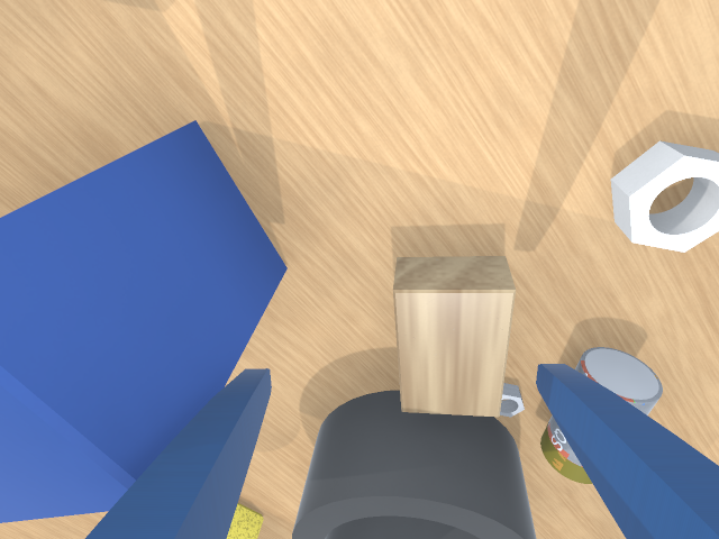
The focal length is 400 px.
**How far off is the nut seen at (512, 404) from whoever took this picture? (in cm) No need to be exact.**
about 17 centimetres

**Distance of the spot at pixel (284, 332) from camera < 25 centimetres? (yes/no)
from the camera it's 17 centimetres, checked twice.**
yes

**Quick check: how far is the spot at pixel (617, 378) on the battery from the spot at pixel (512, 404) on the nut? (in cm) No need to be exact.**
about 4 centimetres

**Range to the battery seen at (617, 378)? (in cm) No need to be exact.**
about 14 centimetres

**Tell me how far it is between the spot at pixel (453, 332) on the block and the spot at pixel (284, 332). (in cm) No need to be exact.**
about 7 centimetres

